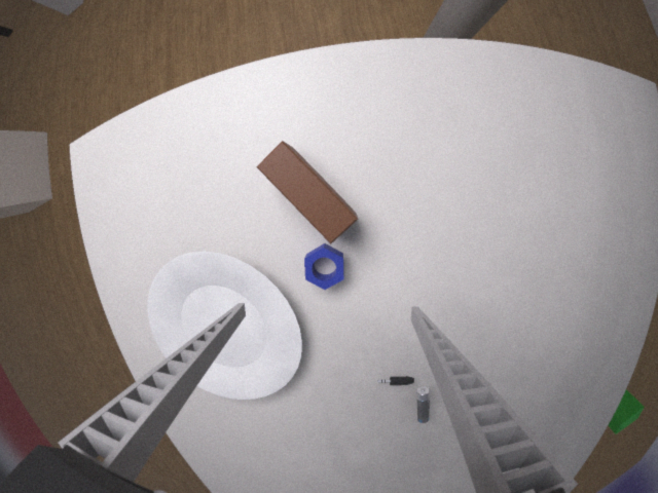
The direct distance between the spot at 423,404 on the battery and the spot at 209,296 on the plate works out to 0.252 meters.
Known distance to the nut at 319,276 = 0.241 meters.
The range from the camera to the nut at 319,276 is 0.241 meters.
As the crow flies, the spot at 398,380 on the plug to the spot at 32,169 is 1.828 meters.
